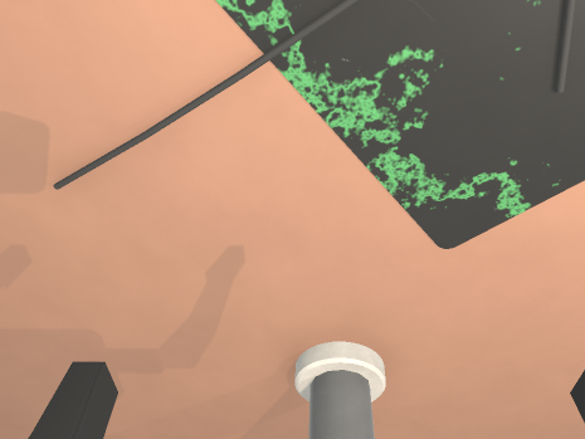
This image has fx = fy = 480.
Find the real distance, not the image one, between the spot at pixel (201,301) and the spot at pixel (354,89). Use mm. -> Approximately 236 mm
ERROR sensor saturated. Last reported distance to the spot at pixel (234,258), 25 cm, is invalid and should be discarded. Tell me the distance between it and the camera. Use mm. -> Approximately 392 mm
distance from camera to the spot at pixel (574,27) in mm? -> Approximately 265 mm
